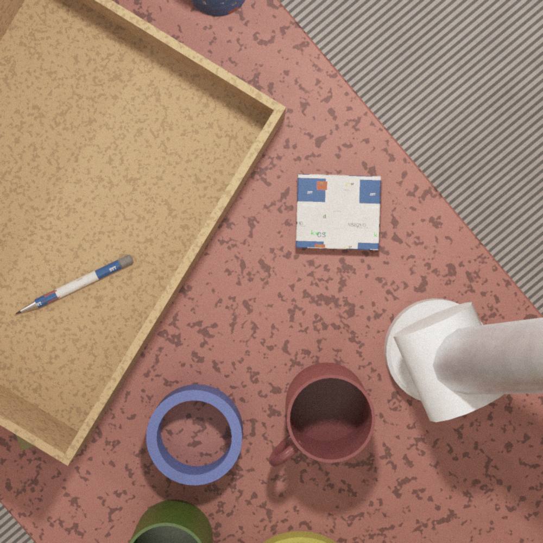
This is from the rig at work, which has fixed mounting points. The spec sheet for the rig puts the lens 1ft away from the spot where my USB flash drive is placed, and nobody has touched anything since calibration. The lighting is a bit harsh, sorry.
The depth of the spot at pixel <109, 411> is 4.5ft.
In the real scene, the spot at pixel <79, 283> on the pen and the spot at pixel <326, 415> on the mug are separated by 1ft, point to point.
